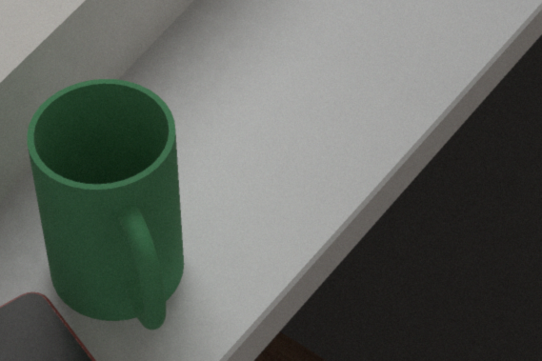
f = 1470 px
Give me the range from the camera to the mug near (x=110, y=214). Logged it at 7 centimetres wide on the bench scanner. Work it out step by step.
Actual span ≈ 7.0 cm (as stated)
Edges: (39, 210), (179, 201)
Span in the image = √((179 - 39)² + (210 - 201)²) = 140 px
Distance = focal length · actual span / span in the image = 1470 · 7.0 / 140 = 73.5 cm
